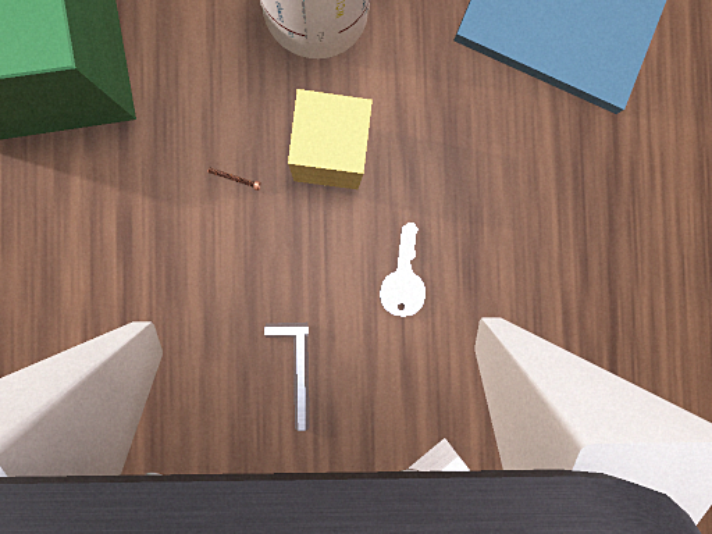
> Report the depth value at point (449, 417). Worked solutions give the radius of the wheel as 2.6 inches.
8.7 inches
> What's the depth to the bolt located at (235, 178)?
8.5 inches
